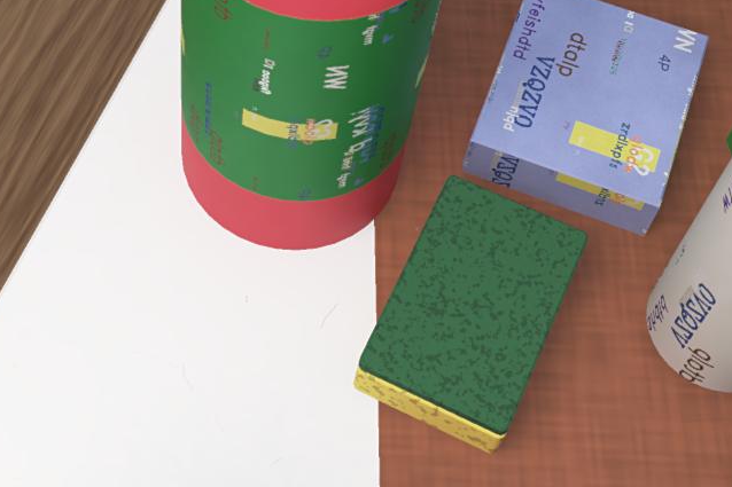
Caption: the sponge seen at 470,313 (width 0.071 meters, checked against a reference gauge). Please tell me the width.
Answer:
I'll go with the given 0.071 meters.
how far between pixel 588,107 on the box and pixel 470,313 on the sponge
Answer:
It comes to 0.131 meters.
